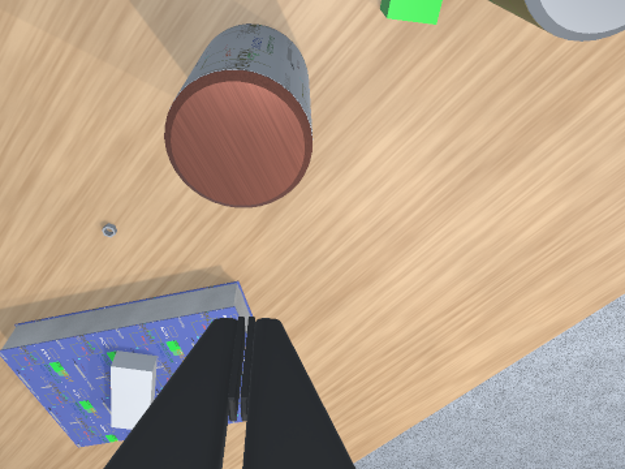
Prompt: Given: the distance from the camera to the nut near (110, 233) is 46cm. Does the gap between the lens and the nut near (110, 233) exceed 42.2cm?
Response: yes

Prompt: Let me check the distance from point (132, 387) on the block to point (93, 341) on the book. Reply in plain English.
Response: Straight line: 6.1cm.

